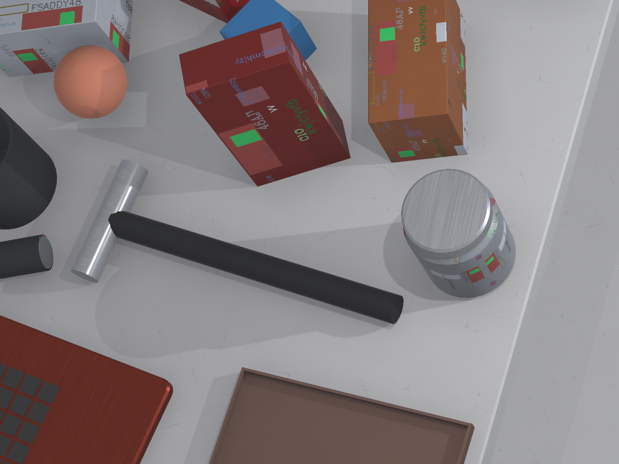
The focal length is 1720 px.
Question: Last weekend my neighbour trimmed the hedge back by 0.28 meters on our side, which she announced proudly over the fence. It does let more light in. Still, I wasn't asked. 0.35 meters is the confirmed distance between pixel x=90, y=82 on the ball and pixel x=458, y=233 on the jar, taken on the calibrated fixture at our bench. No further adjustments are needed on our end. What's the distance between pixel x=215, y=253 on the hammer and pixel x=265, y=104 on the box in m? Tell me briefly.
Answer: Straight line: 0.14 meters.

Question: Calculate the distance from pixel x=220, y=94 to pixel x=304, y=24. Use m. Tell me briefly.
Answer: 0.2 meters

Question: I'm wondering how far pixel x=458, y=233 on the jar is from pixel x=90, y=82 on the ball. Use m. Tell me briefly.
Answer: 0.35 meters

